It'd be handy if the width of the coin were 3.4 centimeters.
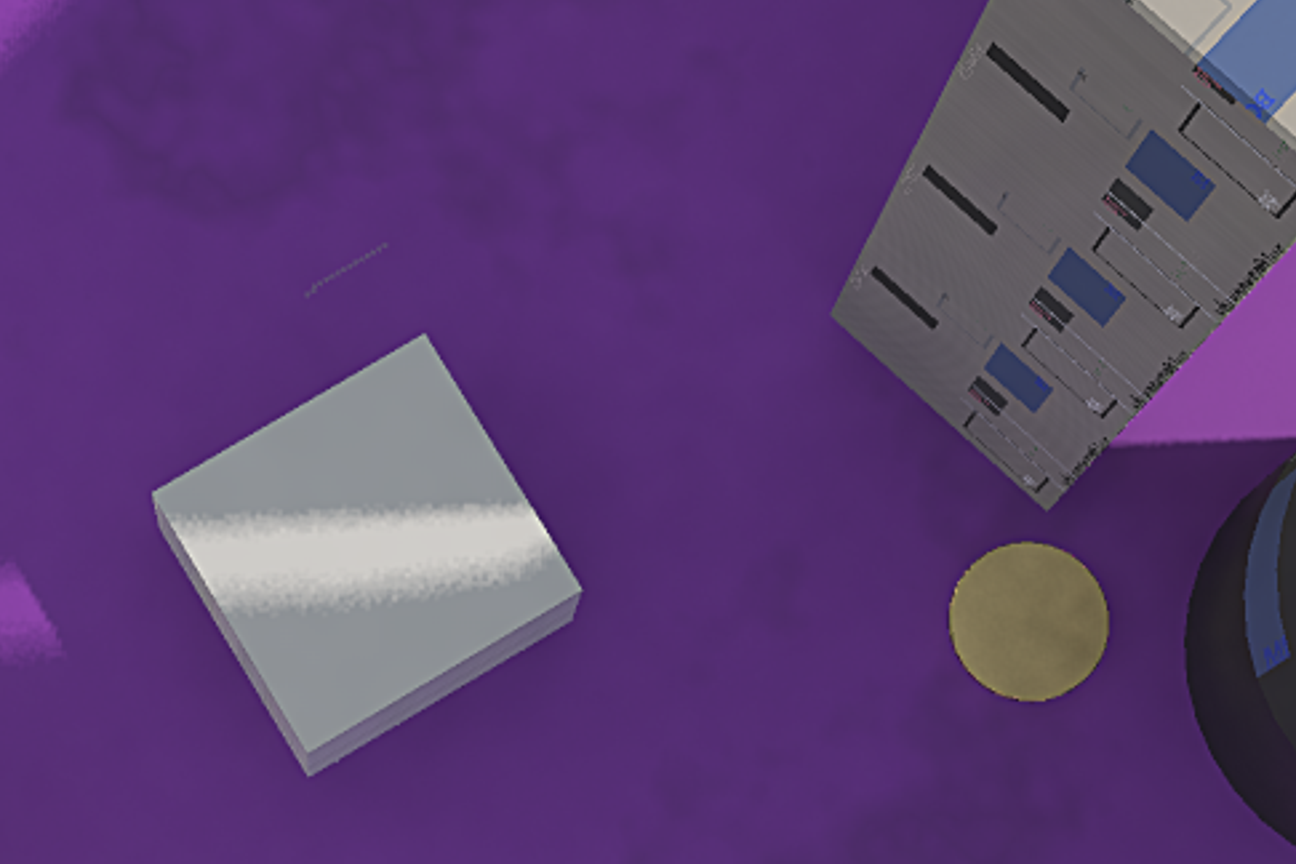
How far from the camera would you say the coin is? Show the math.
True size ≈ 2.1 cm
Endpoints: (972, 566), (1085, 679)
Size in pixels = √((1085 - 972)² + (679 - 566)²) = 160 px
Focal length ≈ 4470 px
Distance = focal length × true size / size in pixels = 4470 × 2.1 / 160 = 58.7 cm
